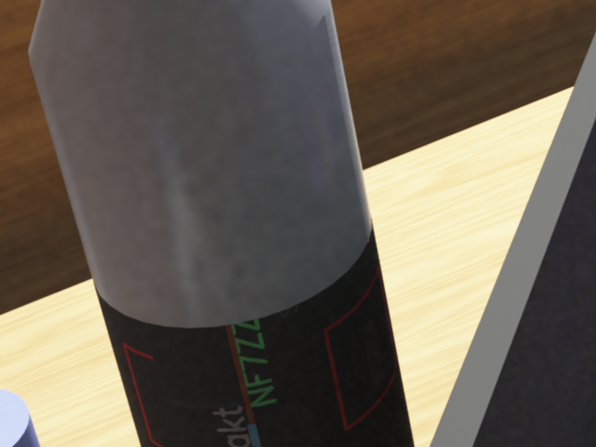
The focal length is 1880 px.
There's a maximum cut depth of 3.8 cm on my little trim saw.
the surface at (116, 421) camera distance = 77.3 cm
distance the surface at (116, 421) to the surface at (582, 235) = 27.5 cm
